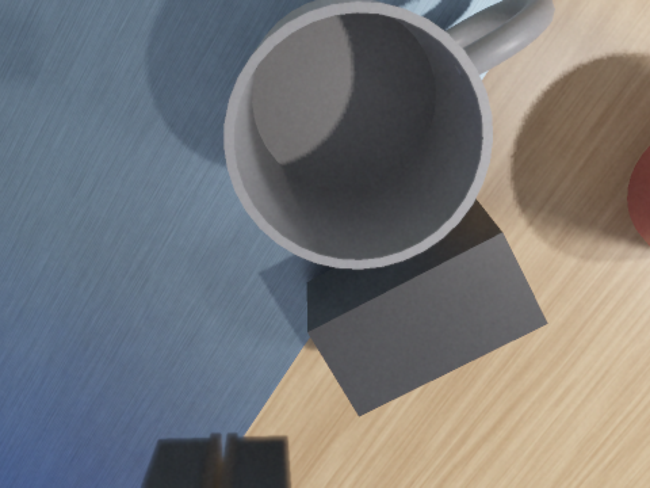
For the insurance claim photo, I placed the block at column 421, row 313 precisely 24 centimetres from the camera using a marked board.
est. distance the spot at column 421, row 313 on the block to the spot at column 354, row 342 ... 2 centimetres
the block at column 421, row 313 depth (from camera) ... 24 centimetres
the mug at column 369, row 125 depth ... 26 centimetres
